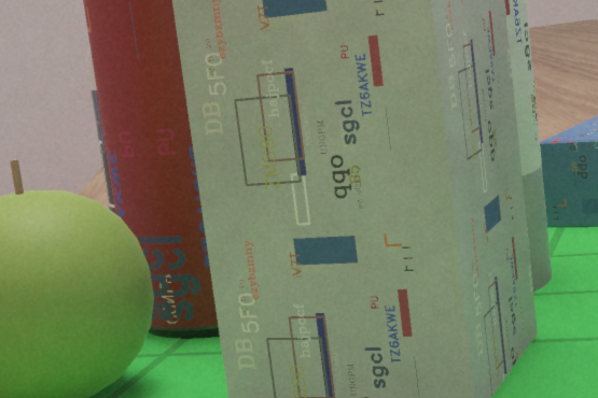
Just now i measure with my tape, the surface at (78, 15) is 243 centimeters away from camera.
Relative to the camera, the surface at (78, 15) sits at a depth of 243 centimeters.
